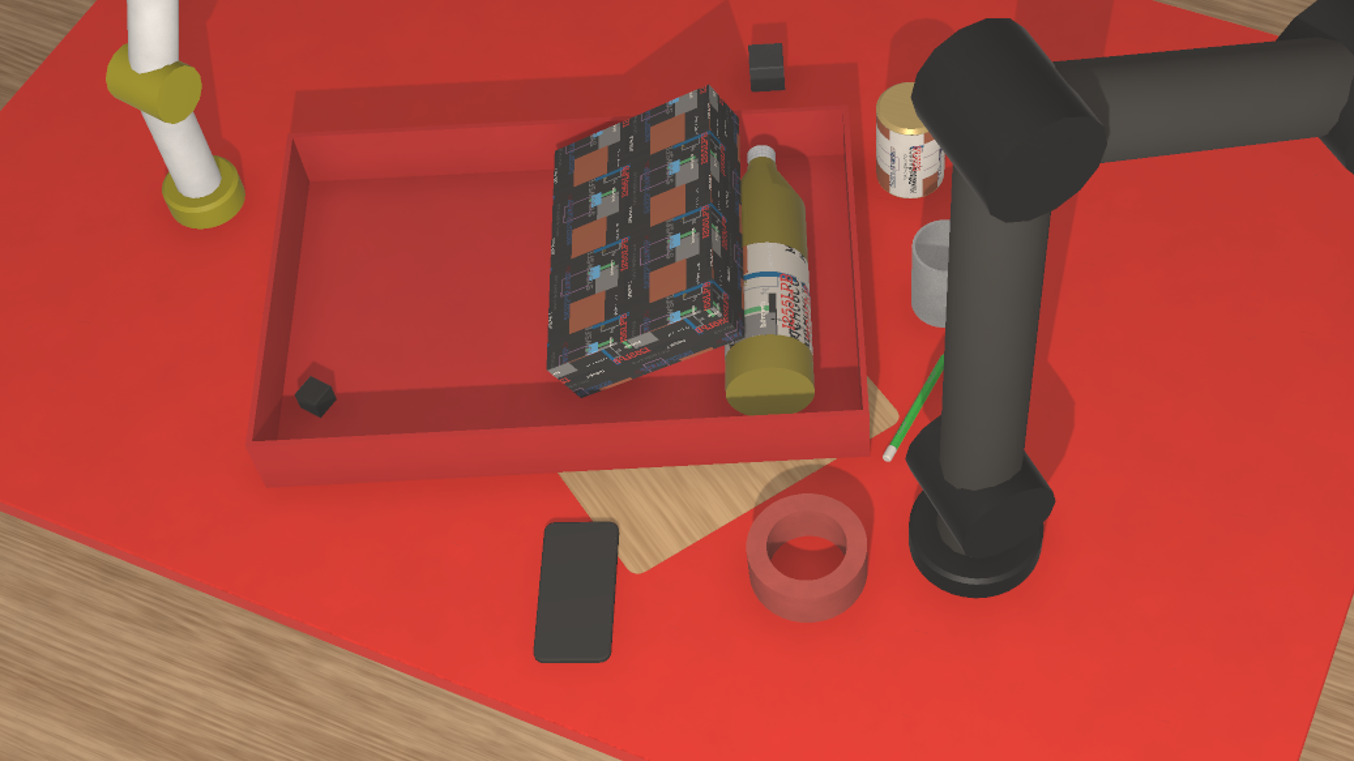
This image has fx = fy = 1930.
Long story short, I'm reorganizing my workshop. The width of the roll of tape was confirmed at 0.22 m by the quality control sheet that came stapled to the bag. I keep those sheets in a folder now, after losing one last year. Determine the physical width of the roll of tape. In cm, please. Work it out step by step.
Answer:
Physical size = 22.0 cm (given)
No estimate is needed, so the answer is 22.0 cm.
